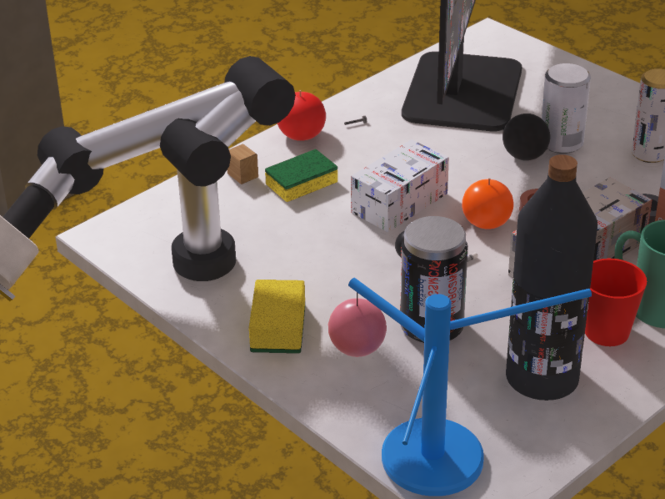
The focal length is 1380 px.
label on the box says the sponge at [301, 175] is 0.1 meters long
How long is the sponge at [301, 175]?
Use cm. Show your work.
Physical span ~ 10.0 cm (from the question)
So the length is 10.0 cm.
